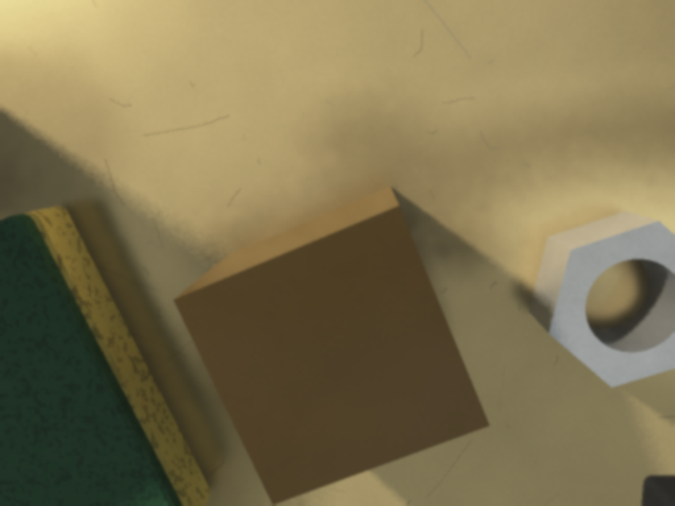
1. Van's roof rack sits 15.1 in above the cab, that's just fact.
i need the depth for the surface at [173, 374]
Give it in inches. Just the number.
7.3
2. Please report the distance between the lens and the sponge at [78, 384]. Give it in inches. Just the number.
6.3
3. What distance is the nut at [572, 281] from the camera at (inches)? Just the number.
6.1
